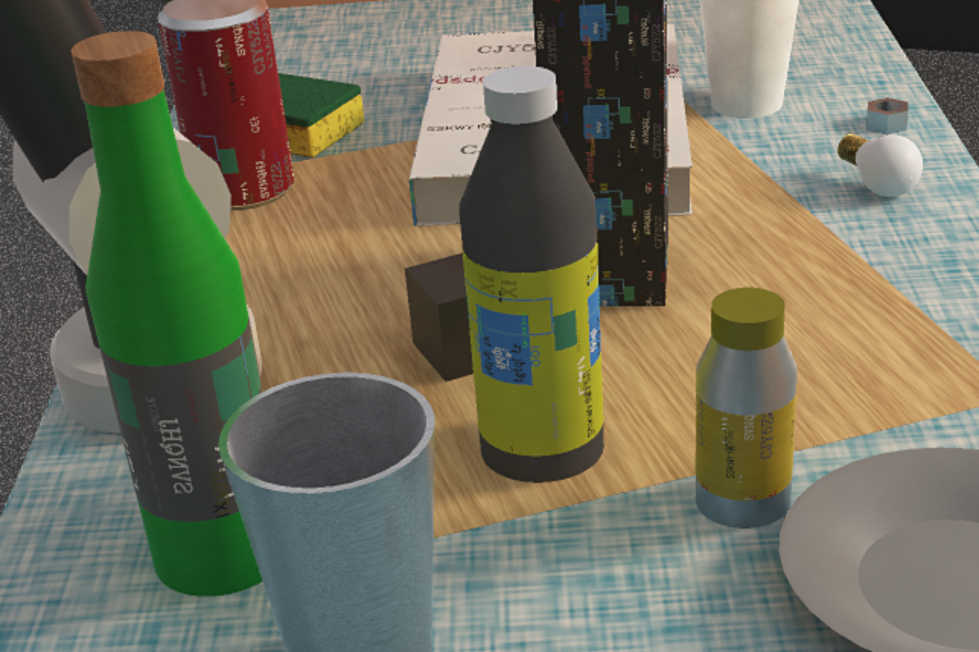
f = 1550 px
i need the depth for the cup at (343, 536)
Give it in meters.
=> 0.534 meters
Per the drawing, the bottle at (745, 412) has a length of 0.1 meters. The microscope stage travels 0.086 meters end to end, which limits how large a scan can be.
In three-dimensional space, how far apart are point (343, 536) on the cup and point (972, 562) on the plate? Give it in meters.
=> 0.257 meters
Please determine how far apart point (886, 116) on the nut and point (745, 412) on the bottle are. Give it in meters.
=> 0.416 meters
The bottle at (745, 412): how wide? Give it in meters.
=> 0.039 meters
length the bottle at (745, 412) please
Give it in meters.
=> 0.1 meters
